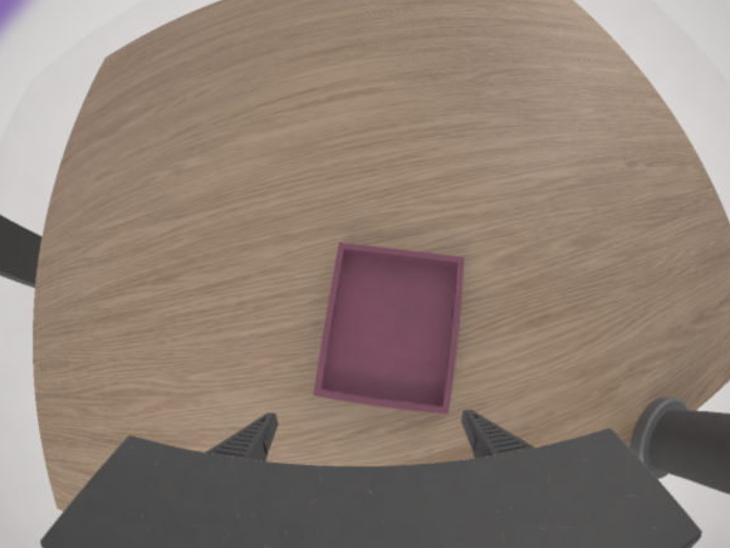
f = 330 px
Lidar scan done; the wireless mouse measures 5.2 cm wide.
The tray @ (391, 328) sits 27.5 cm from the camera.
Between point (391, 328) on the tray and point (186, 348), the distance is 20.3 cm.
